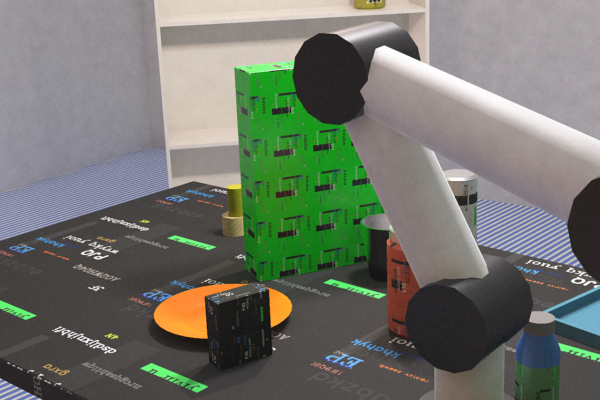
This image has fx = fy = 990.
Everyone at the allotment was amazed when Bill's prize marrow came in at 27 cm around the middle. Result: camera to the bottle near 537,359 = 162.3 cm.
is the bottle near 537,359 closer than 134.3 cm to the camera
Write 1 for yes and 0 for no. 0
